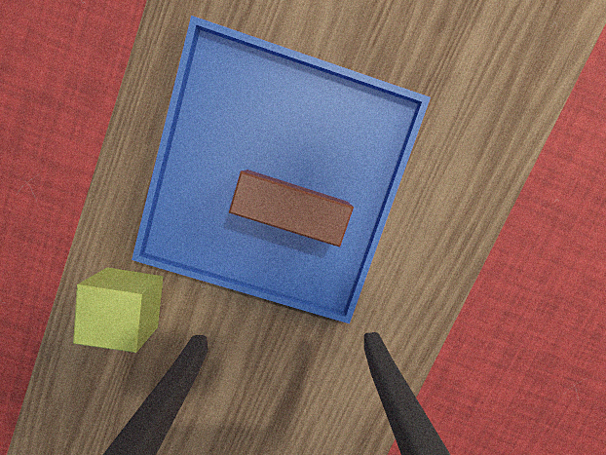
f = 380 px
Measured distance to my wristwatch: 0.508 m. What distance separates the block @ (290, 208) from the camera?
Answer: Approx. 0.227 m
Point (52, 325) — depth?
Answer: Approx. 0.279 m
